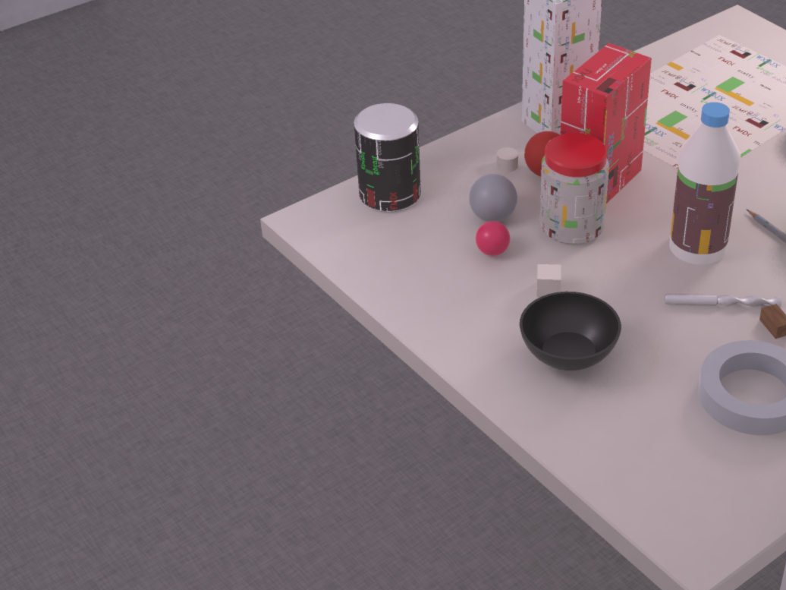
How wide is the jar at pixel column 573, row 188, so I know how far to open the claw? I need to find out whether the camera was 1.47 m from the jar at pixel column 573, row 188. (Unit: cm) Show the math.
Depth ≈ 156.2 cm
Edges: (541, 186), (606, 190)
Size in the image = √((606 − 541)² + (190 − 186)²) = 65 px
Focal length ≈ 1380 px
Actual size = depth × size in the image ÷ focal length = 156.2 × 65 ÷ 1380 = 7.4 cm
